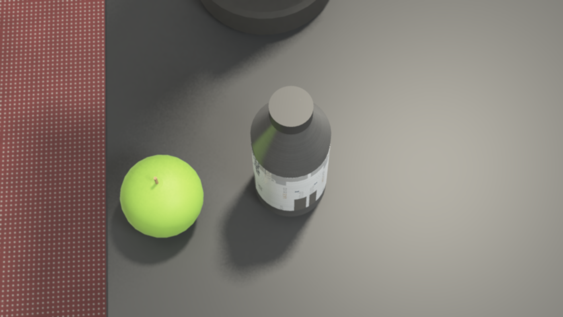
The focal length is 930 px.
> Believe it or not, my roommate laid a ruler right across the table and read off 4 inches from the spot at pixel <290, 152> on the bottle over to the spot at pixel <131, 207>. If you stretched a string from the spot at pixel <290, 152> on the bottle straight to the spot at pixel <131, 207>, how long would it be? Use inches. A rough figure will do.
4 inches
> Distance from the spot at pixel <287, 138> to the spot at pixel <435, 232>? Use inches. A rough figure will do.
5 inches
